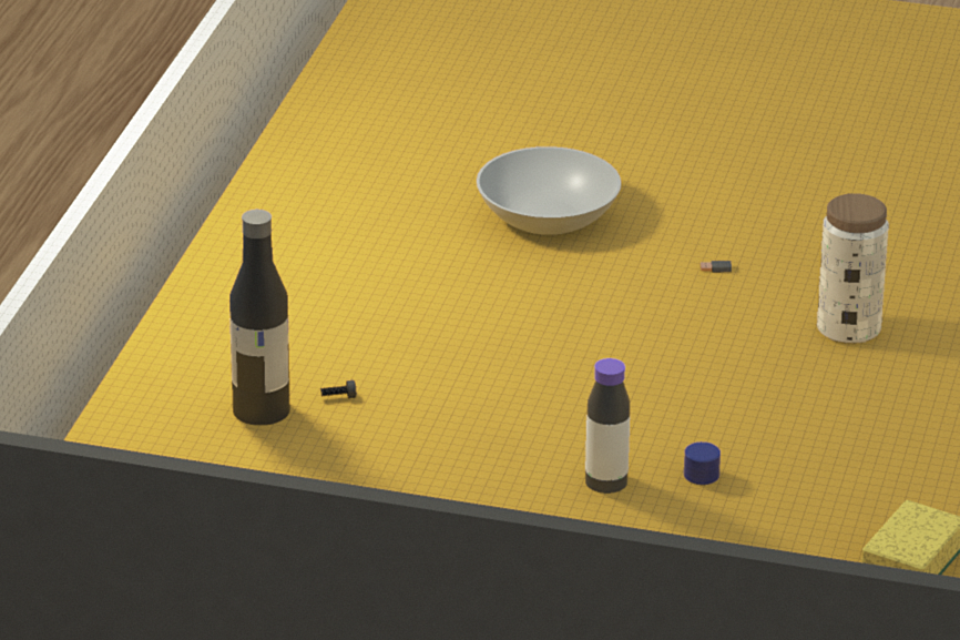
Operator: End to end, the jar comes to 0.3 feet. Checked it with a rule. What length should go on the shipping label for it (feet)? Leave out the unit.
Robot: 0.3
